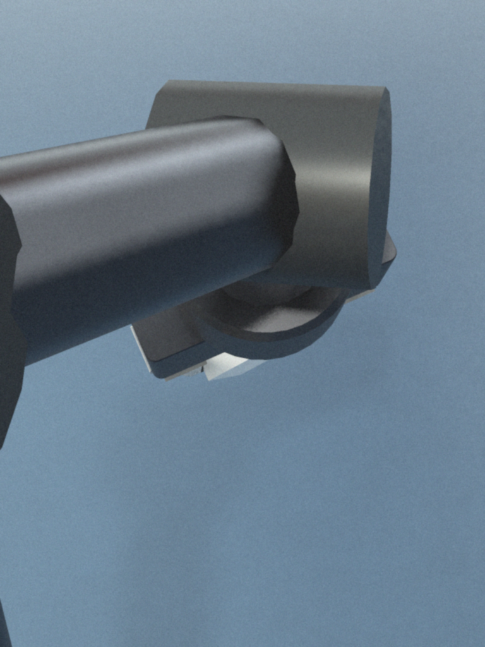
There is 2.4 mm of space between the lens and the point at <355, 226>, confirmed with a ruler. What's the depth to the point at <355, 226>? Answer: It looks closer to 307 mm, so I'd double-check that 2.4 mm.
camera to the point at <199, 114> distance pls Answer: approx. 319 mm
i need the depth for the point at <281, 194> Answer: approx. 301 mm
